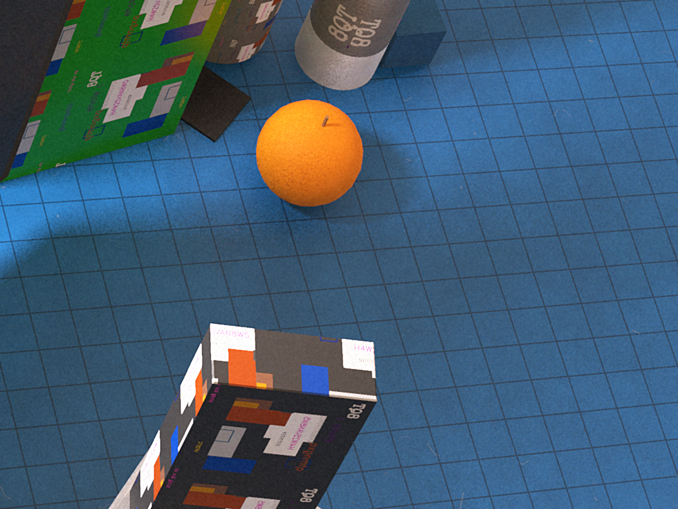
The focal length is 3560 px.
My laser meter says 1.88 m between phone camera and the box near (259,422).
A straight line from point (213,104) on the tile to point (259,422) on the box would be 0.61 m long.
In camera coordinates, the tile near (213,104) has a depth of 2.45 m.
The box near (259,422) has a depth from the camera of 1.88 m.
